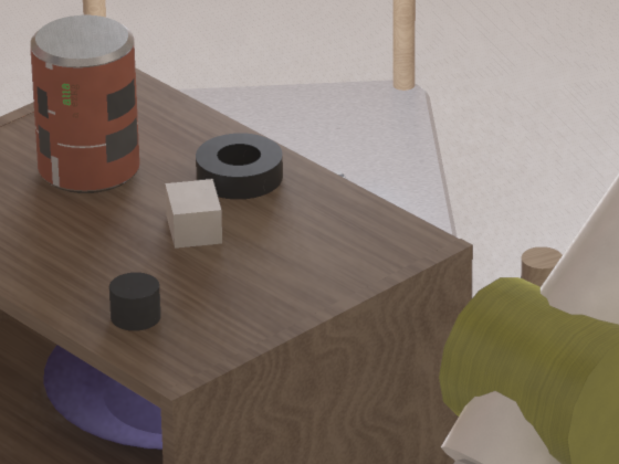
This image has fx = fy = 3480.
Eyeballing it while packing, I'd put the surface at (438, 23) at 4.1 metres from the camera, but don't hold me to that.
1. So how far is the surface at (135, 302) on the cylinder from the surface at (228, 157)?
0.22 metres.
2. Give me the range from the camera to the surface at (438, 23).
5.45 metres.
